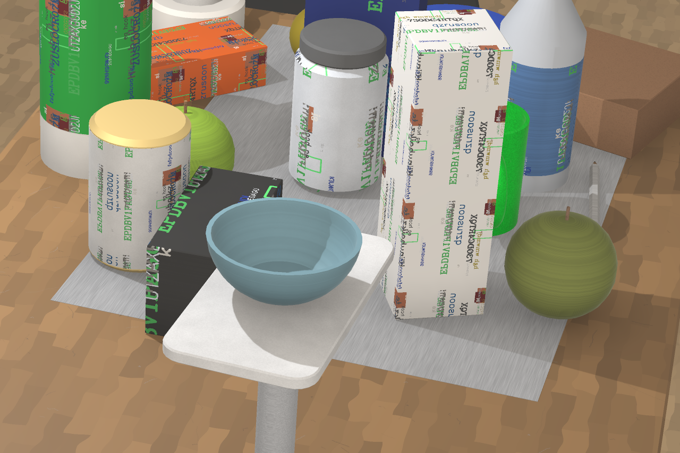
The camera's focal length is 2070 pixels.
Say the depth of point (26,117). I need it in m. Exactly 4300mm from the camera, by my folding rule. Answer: 4.3 meters.
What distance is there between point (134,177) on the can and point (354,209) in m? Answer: 0.26 meters.
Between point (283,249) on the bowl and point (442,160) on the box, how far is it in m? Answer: 0.25 meters.
